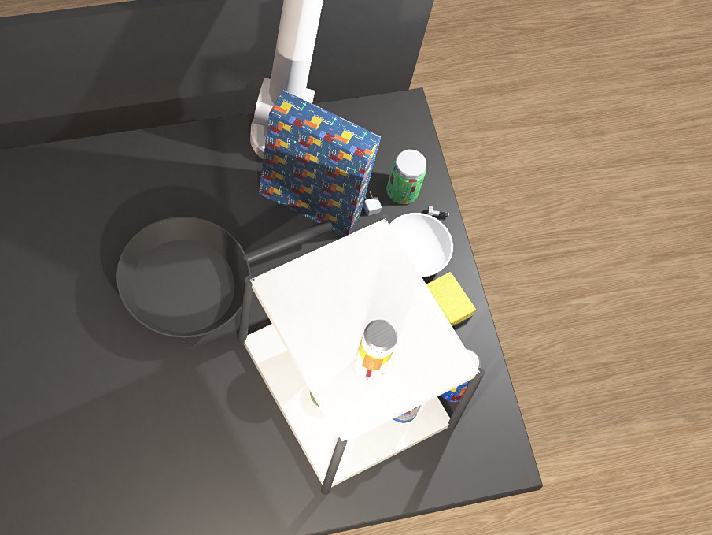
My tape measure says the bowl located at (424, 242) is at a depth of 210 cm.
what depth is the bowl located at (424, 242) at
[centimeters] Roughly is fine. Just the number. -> 210
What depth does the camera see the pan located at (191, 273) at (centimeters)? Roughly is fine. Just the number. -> 204
